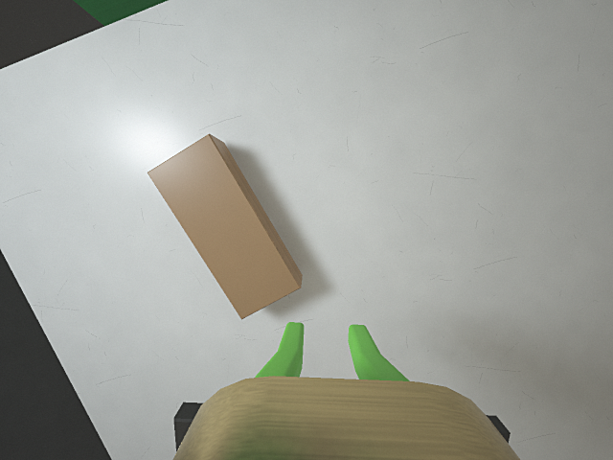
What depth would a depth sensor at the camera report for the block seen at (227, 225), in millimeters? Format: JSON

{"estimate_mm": 194}

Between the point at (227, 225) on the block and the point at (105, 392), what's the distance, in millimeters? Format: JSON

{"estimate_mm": 245}

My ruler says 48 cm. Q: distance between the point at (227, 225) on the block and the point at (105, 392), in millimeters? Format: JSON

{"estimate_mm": 480}

